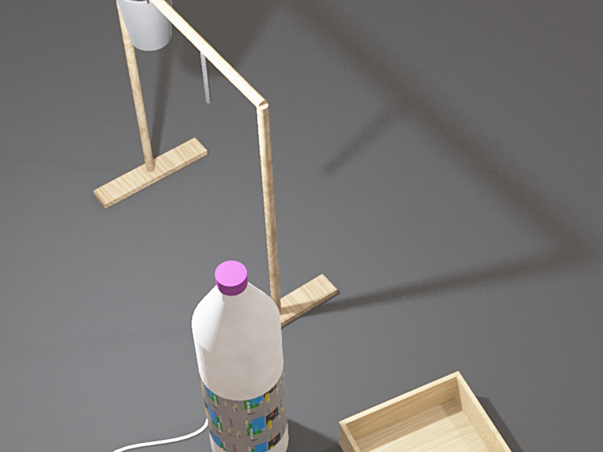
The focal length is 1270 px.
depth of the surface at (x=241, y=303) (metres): 1.22
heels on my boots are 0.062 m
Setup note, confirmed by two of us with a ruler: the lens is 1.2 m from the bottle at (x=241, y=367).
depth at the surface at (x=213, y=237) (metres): 1.57
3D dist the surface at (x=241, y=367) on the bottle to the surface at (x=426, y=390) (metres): 0.26
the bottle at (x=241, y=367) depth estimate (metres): 1.2
